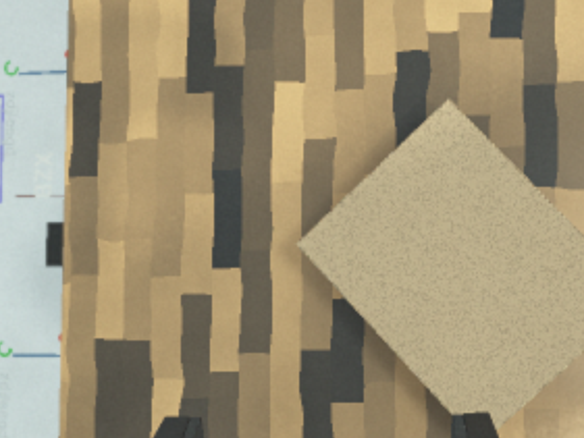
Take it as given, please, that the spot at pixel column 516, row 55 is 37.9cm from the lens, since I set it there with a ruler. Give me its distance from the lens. 37.9cm.
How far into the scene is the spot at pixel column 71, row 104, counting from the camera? 43.8cm.
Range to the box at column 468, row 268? 33cm.
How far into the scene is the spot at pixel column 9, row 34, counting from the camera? 137.8cm.
